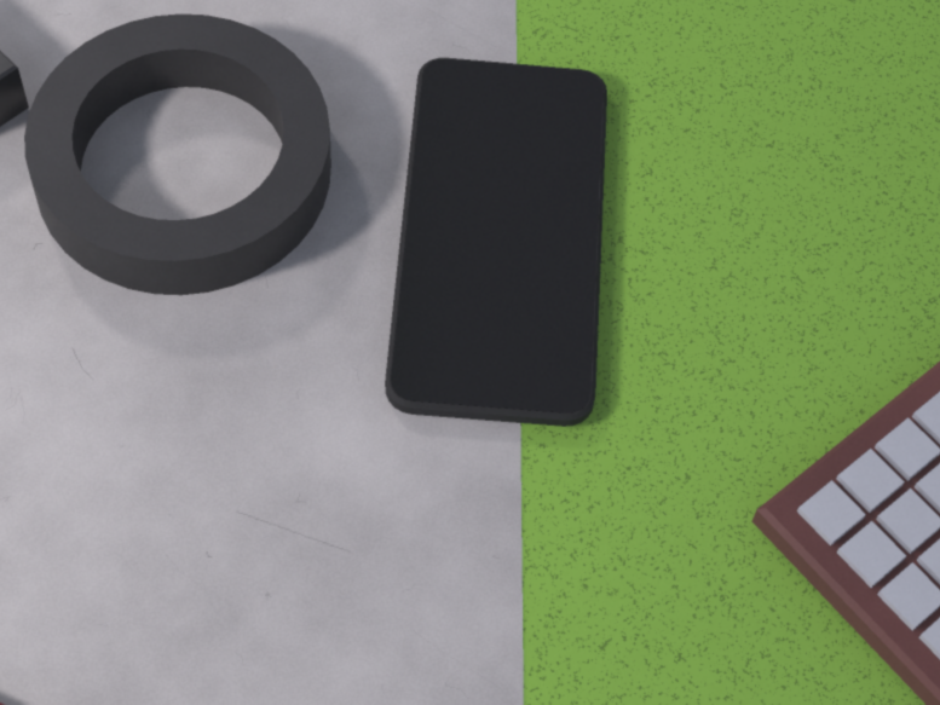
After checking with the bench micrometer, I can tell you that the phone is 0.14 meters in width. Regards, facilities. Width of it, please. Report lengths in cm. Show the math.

Physical size ≈ 14.0 cm, as given
There's nothing to calculate: the width is 14.0 cm.
